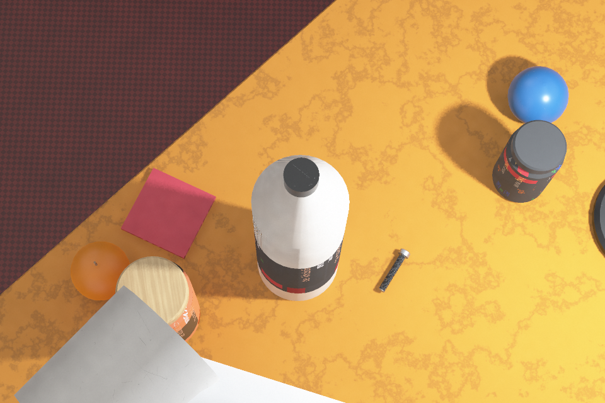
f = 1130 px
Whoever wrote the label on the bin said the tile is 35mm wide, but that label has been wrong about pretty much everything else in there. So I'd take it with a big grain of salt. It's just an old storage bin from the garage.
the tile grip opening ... 78mm.
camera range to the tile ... 1239mm.
